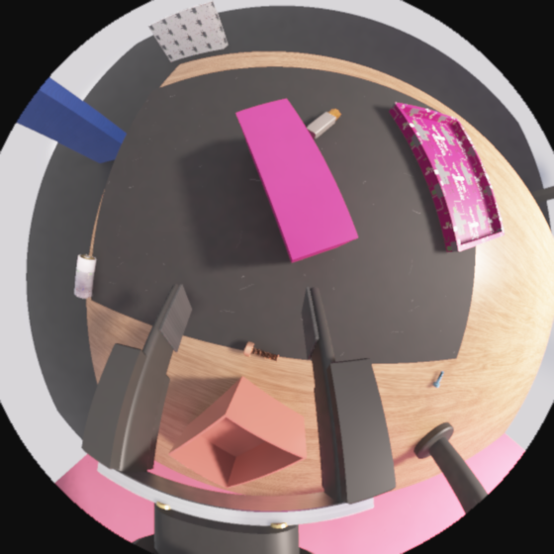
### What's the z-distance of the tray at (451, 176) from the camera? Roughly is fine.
Depth: 0.16 m.

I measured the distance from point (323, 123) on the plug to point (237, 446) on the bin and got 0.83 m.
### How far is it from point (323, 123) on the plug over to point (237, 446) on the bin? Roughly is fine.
Straight line: 0.83 m.

